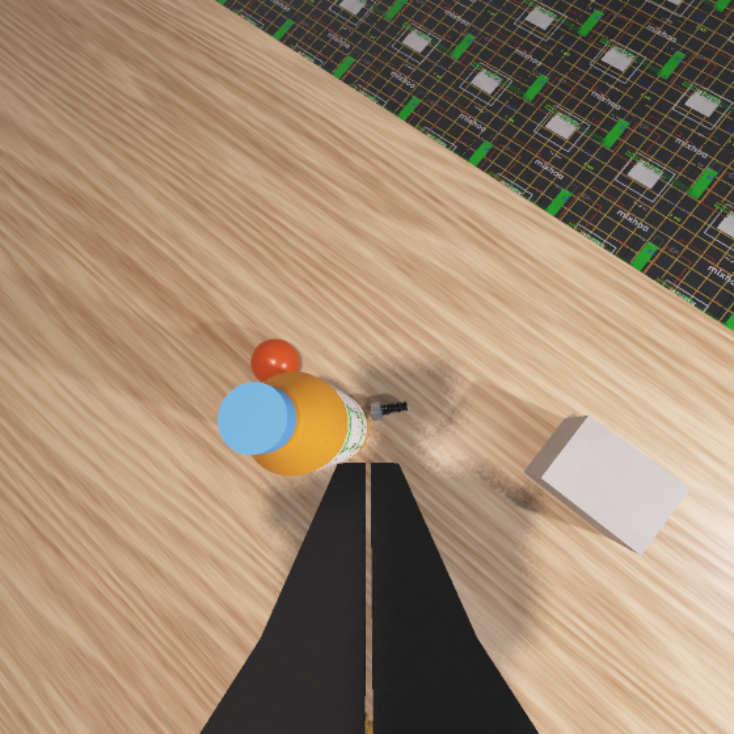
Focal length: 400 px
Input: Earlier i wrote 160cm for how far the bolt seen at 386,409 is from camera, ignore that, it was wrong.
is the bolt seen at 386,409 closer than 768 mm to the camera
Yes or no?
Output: yes
